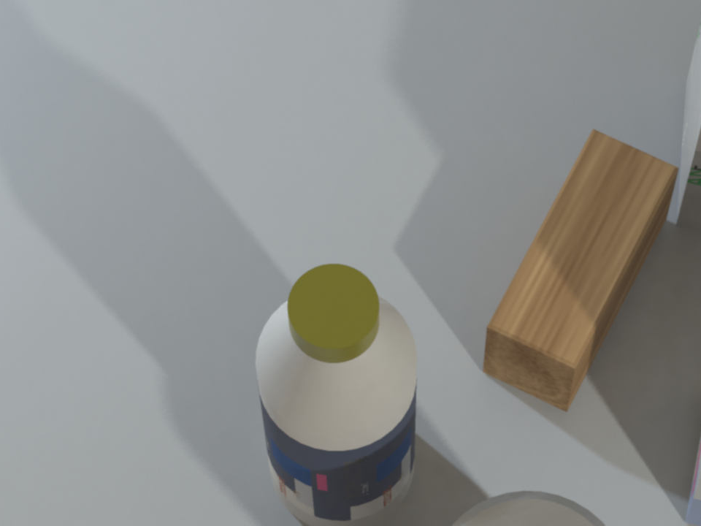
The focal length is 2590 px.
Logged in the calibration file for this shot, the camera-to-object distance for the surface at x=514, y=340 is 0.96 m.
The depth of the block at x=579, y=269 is 0.969 m.
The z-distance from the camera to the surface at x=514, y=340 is 0.96 m.
